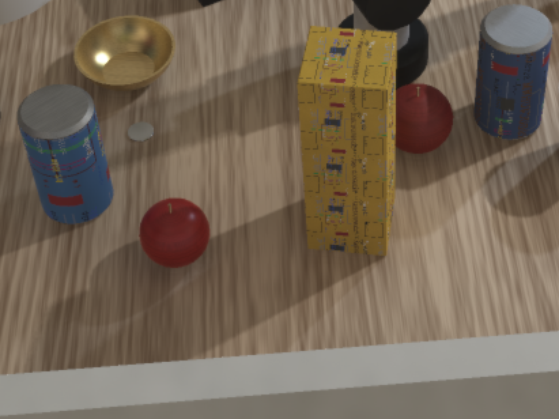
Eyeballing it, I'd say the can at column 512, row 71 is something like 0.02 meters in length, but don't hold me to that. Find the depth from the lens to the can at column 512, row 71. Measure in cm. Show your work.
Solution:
Actual size ≈ 13.2 cm
Edges: (508, 139), (517, 5)
Size in the image = √((517 - 508)² + (139 - 5)²) = 134 px
Focal length ≈ 1320 px
Depth = focal length × actual size / size in the image = 1320 × 13.2 / 134 = 130.0 cm
